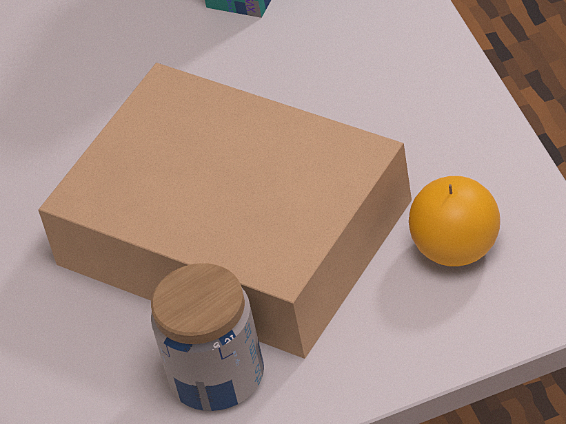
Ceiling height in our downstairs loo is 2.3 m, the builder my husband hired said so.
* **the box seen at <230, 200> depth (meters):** 1.89
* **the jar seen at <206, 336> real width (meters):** 0.08
